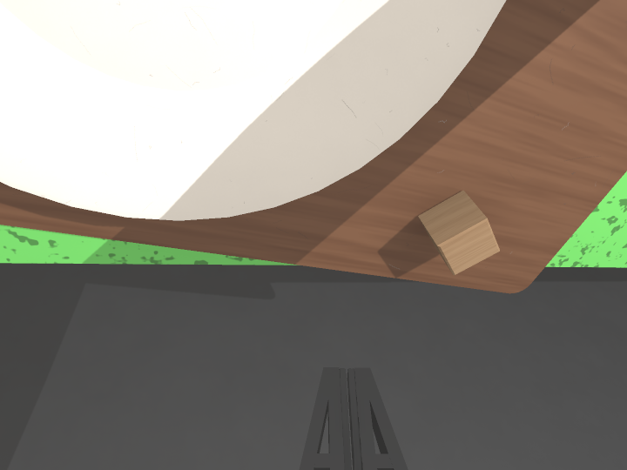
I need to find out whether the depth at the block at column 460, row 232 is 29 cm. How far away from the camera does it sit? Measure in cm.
Looks like 24.5 cm.
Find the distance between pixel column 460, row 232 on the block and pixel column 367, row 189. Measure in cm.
5.7 cm or so.
